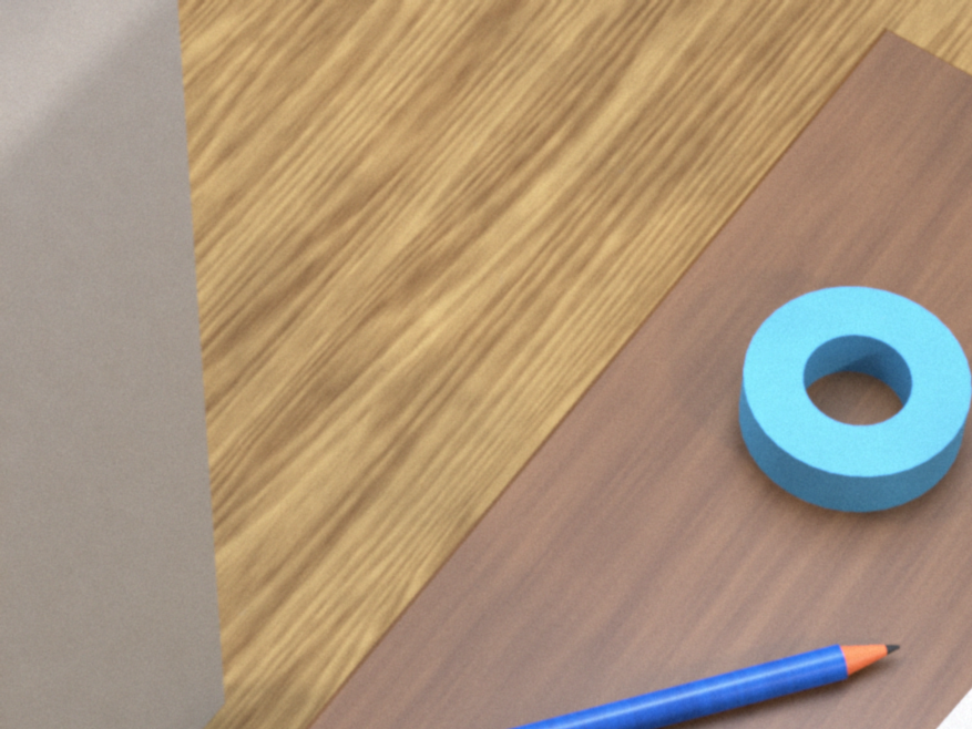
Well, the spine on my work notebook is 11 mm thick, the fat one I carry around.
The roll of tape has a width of 65 mm.
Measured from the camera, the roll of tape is 1157 mm away.
